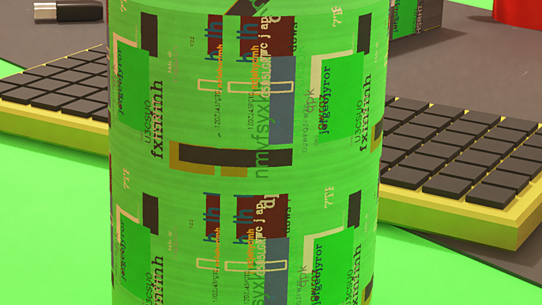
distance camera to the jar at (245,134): 32 cm
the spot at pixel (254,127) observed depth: 32 cm
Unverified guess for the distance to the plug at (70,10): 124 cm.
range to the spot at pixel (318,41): 32 cm
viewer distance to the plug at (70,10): 79 cm
